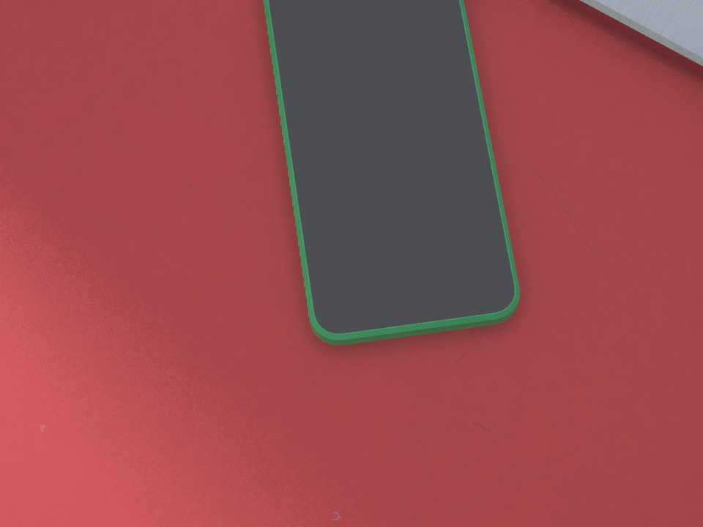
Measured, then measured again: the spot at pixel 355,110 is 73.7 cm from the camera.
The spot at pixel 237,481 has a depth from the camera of 68.6 cm.
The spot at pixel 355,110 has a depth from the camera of 73.7 cm.
